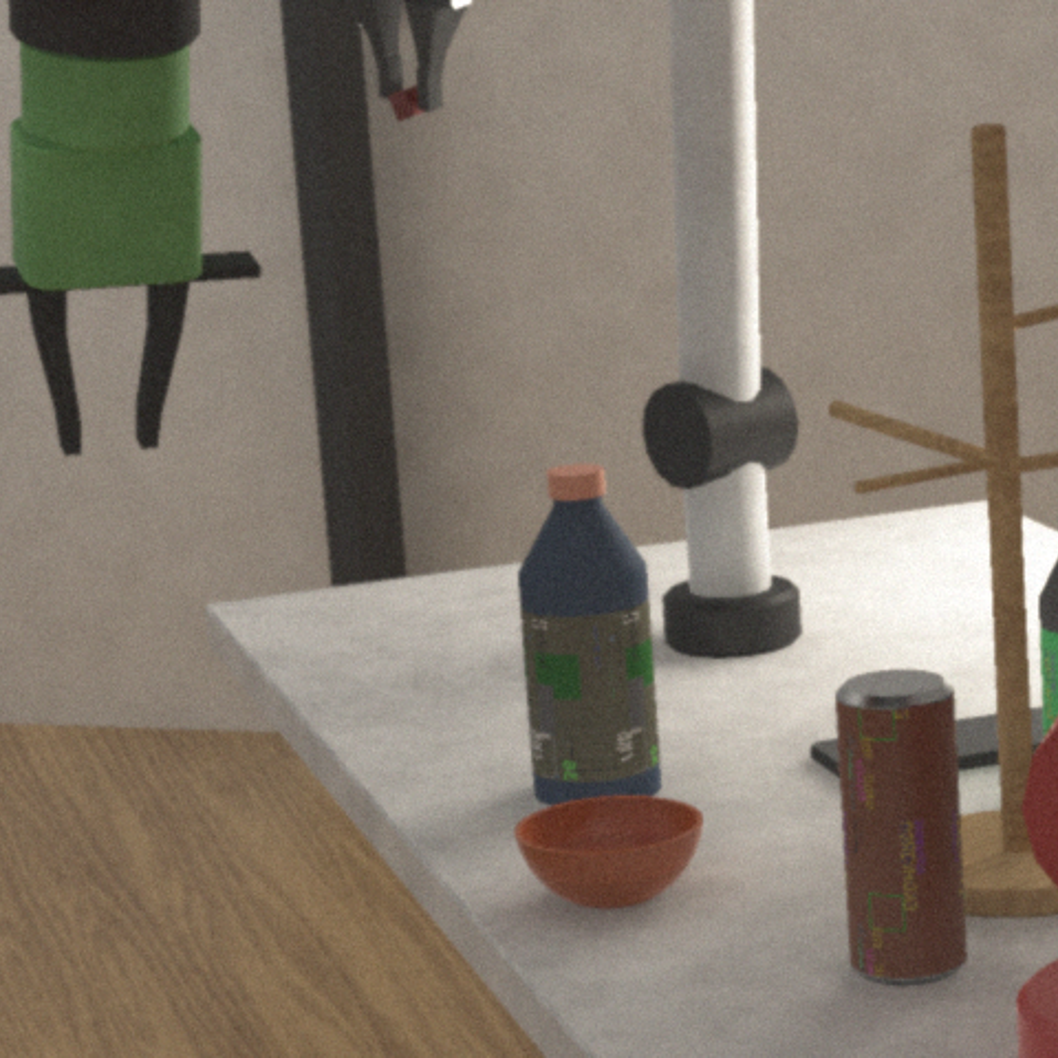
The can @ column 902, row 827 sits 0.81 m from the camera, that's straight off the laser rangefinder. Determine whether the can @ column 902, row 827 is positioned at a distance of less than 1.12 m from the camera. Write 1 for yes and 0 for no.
1
